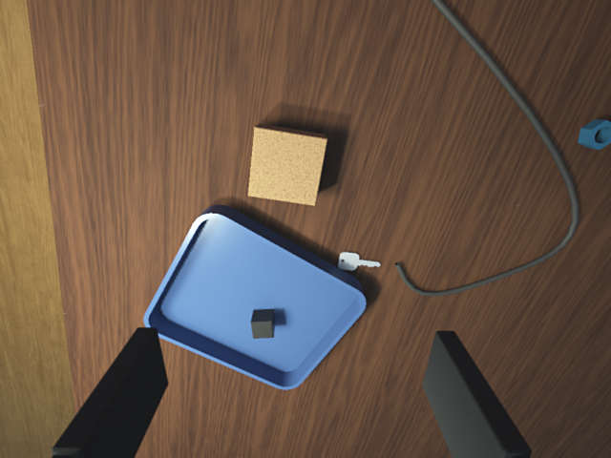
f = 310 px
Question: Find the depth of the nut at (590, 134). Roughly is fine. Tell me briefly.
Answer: The nut at (590, 134) is at a depth of 32 cm.

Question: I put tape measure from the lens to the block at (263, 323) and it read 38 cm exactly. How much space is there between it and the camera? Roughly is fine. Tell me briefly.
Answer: In camera coordinates, the block at (263, 323) has a depth of 38 cm.

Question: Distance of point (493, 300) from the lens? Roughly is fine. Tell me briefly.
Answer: Along the camera's viewing axis, point (493, 300) is 41 cm out.

